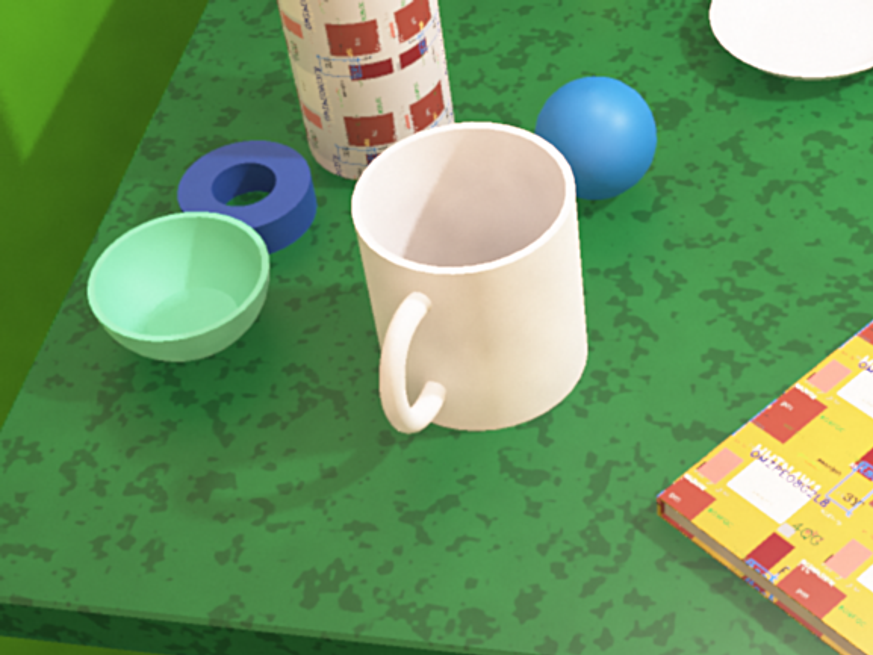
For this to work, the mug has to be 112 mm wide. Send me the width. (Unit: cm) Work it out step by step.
Depth ~ 72.7 cm
Edges: (368, 286), (579, 267)
Span in the image = sqrt((579 - 368)**2 + (286 - 267)**2) = 212 px
Focal length ~ 1760 px
True span = depth * span in the image / focal length = 72.7 * 212 / 1760 = 8.8 cm
